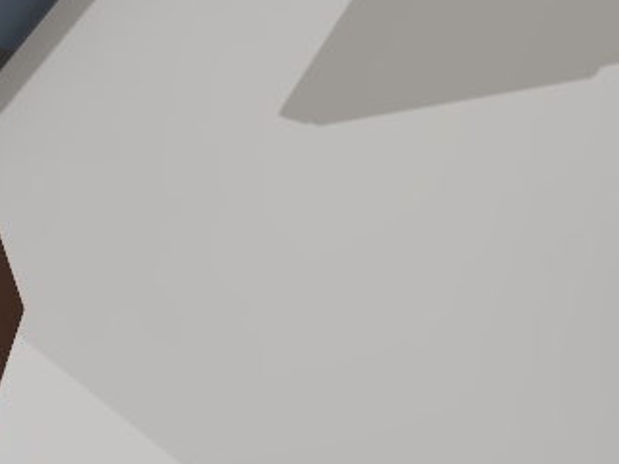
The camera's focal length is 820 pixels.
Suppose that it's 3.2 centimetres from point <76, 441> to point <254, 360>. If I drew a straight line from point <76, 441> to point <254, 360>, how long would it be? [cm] 3.2 cm
